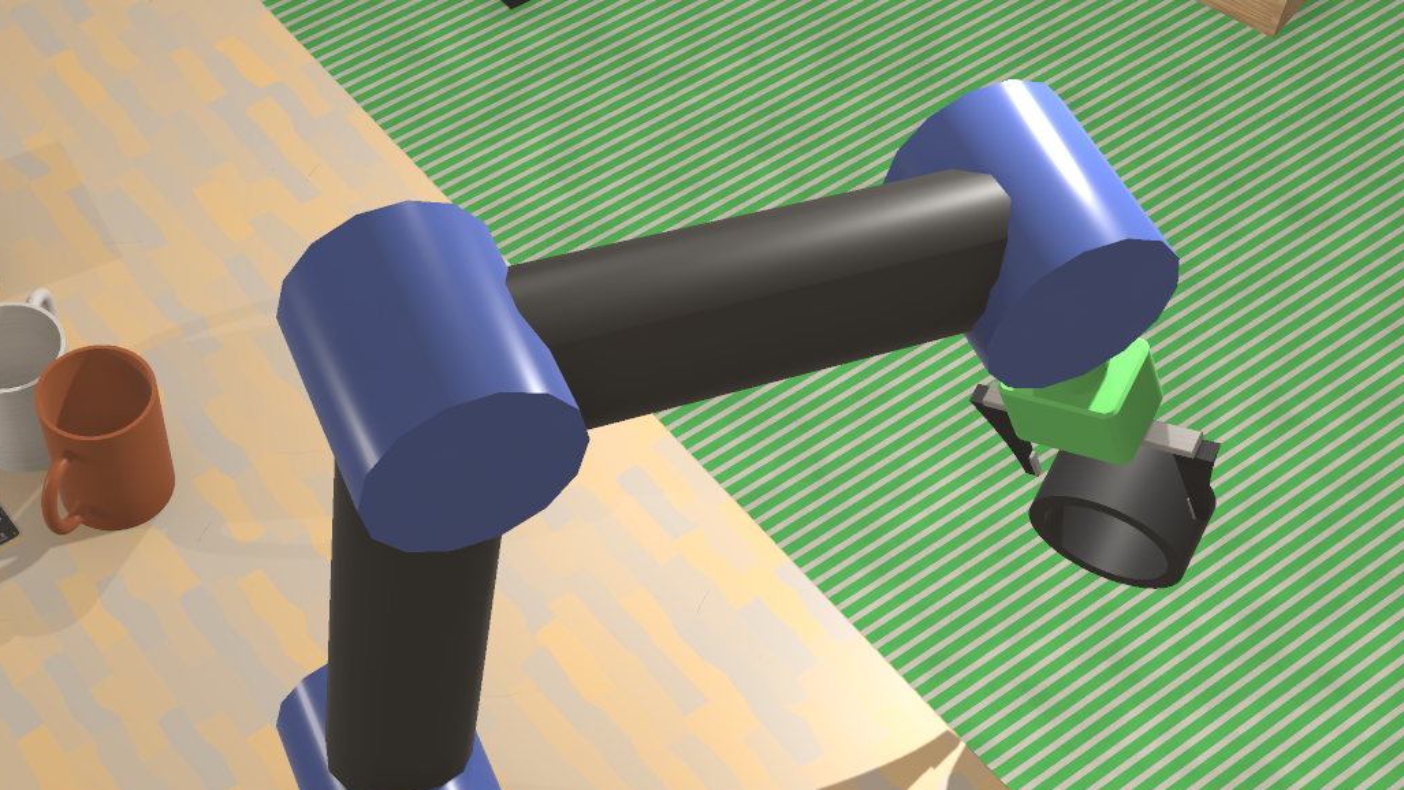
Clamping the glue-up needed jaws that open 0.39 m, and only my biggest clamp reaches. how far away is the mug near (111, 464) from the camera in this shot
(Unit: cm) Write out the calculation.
Real size: about 7.6 cm
Edges: (46, 442), (166, 433)
Apparent size = sqrt((166 - 46)^2 + (442 - 433)^2) = 120 px
Focal length: about 2240 px
Depth = focal length * real size / apparent size = 2240 * 7.6 / 120 = 141.9 cm
